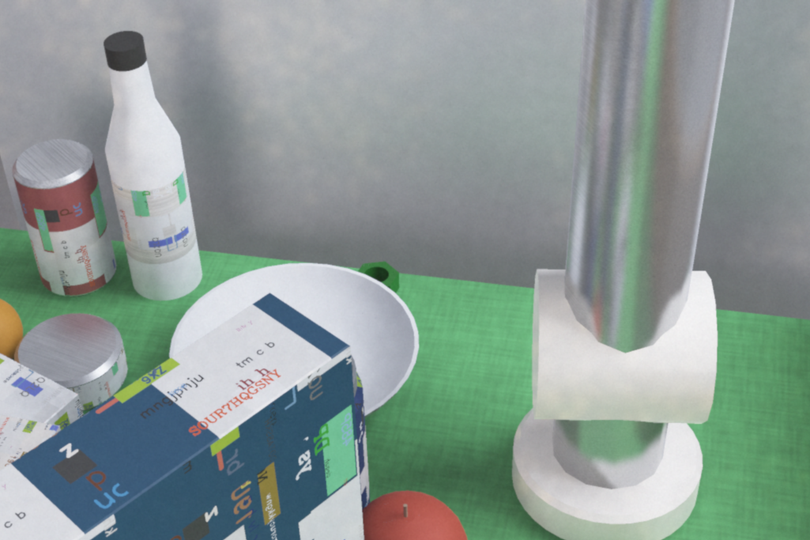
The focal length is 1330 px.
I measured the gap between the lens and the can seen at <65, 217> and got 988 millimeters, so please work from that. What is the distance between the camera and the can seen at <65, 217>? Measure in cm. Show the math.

Distance ≈ 98.8 cm, as given
There's nothing to calculate: the depth is 98.8 cm.
